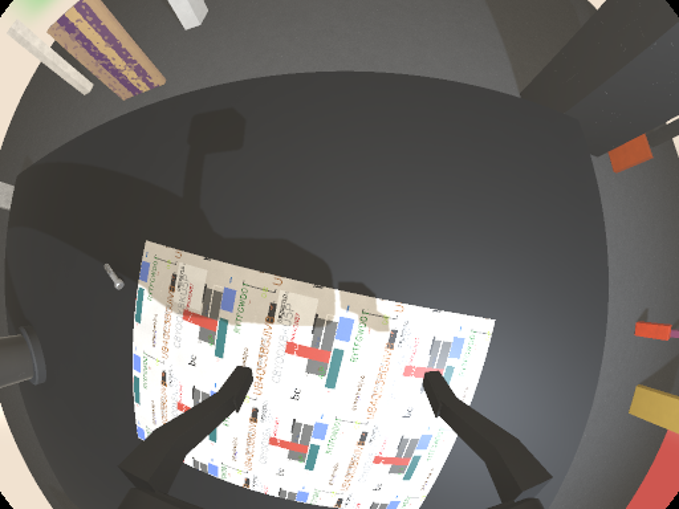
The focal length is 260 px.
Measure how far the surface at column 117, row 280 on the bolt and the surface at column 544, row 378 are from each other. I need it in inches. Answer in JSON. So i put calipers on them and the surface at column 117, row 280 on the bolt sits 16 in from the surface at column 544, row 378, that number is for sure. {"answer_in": 16}
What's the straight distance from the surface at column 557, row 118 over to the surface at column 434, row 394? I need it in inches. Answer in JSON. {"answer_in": 12.6}
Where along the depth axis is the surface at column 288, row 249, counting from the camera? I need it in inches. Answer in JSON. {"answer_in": 7.1}
